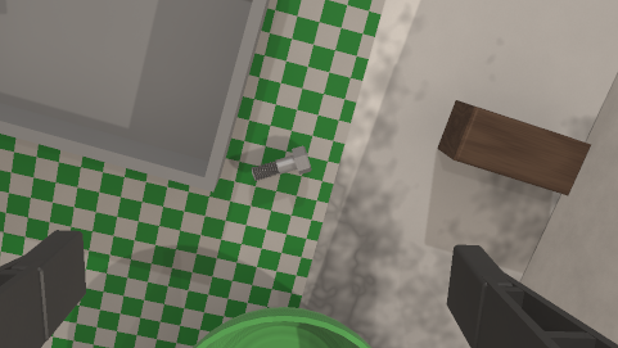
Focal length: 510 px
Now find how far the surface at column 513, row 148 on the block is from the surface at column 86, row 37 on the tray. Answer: Going straight from the surface at column 86, row 37 on the tray to the surface at column 513, row 148 on the block covers 21.5 centimeters.
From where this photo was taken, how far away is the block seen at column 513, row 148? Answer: The scene depth at the block seen at column 513, row 148 is 24.9 centimeters.
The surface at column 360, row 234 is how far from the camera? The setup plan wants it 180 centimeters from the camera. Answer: The depth of the surface at column 360, row 234 is 28.7 centimeters.
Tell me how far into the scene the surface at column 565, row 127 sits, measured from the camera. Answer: The surface at column 565, row 127 is at a depth of 27.8 centimeters.
